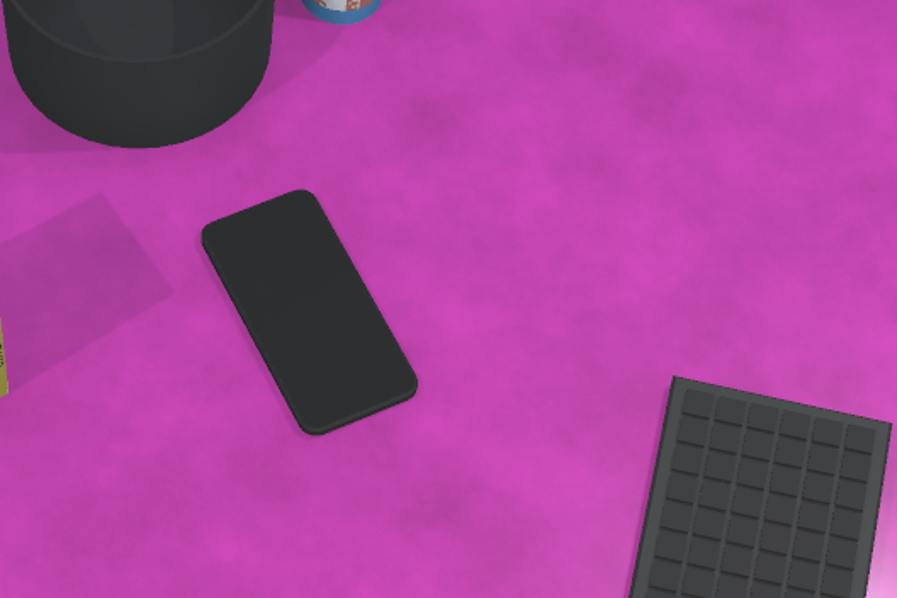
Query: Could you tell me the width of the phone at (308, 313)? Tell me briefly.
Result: Somewhere near 0.08m.
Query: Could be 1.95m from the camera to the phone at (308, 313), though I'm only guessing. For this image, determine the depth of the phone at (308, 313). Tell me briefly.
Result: Roughly 1.84m from the viewpoint.
